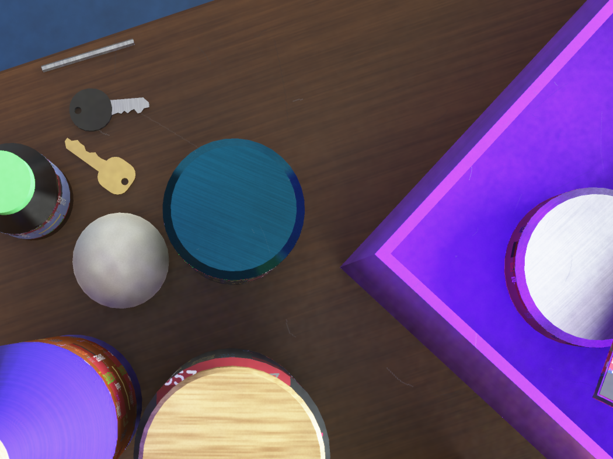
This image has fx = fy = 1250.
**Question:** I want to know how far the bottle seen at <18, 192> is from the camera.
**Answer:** approx. 23.6 in

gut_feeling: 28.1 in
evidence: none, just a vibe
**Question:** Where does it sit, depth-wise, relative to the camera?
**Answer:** approx. 23.6 in

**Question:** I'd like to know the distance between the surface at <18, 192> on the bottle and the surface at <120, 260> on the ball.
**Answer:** approx. 2.9 in

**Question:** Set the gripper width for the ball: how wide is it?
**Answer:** approx. 2 in

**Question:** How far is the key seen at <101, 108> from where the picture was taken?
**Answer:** approx. 27.5 in

